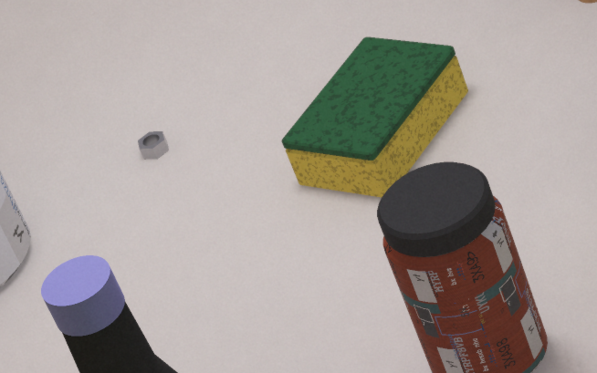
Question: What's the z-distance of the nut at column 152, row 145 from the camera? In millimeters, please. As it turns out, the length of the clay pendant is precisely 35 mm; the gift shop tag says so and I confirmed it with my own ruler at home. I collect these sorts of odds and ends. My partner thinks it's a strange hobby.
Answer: That's 1435 mm.

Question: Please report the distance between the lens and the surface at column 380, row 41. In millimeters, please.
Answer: I'd estimate 1397 mm.

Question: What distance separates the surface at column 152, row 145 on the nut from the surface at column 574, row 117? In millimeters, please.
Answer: About 259 mm, straight-line.

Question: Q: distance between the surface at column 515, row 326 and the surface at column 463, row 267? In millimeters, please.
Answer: approx 51 mm

